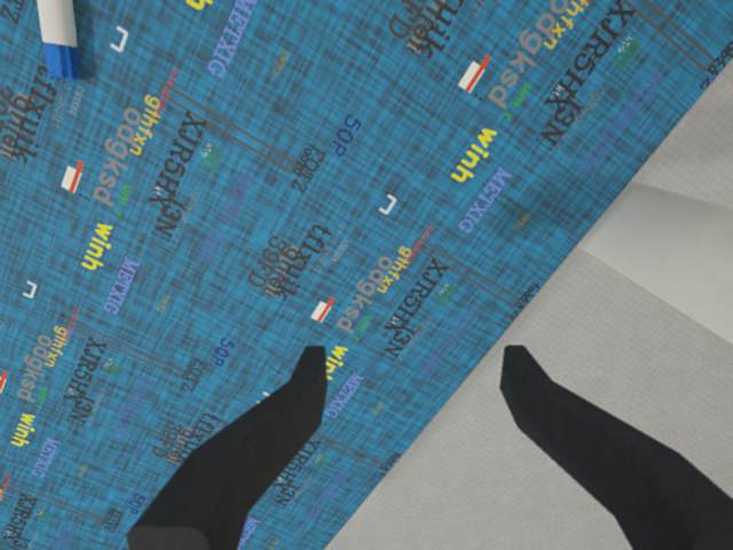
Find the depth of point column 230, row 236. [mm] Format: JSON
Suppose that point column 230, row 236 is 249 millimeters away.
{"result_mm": 249}

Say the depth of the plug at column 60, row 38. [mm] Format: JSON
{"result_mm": 199}

